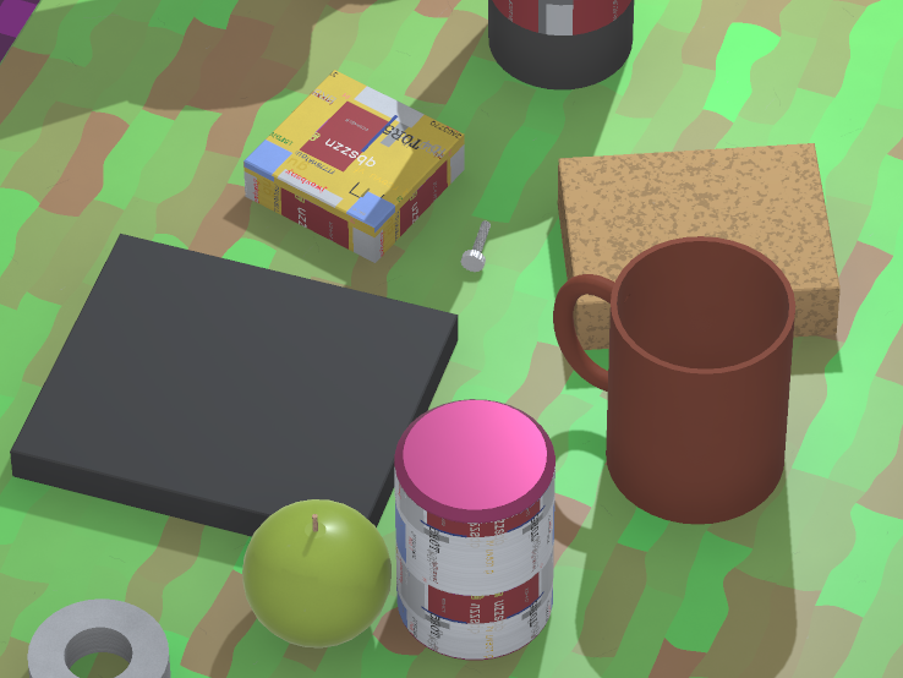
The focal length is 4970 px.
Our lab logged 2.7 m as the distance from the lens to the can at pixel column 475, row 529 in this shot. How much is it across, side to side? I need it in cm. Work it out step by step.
Depth ≈ 270.0 cm (given)
Endpoints: (395, 529), (553, 529)
Size in the image = 553 - 395 = 158 px
True size = depth × size in the image / focal length = 270.0 × 158 / 4970 = 8.6 cm
